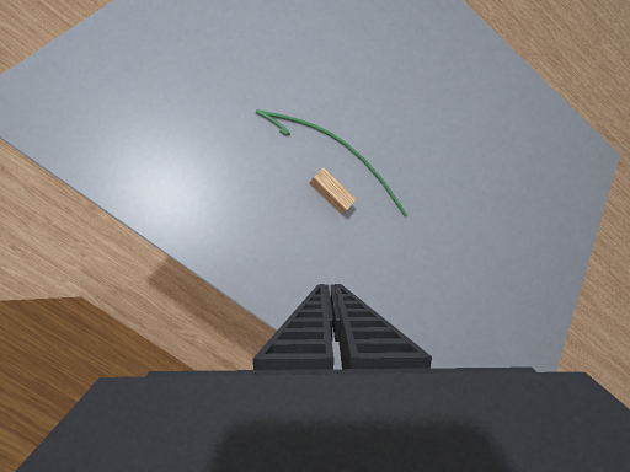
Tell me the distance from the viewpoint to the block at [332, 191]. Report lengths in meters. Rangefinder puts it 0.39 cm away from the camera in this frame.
Roughly 0.387 meters. The 0.39 cm figure must have the wrong number or unit.
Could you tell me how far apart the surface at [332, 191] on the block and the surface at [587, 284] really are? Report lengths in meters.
1.99 meters.
